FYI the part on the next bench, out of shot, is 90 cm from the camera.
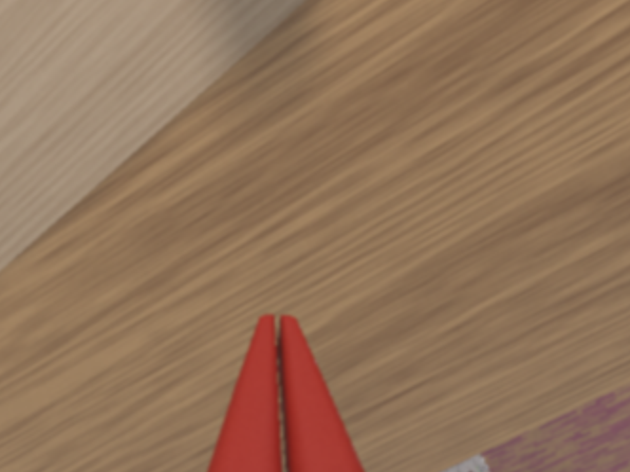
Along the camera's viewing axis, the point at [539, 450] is 268 cm out.
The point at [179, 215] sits 43 cm from the camera.
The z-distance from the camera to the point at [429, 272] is 54 cm.
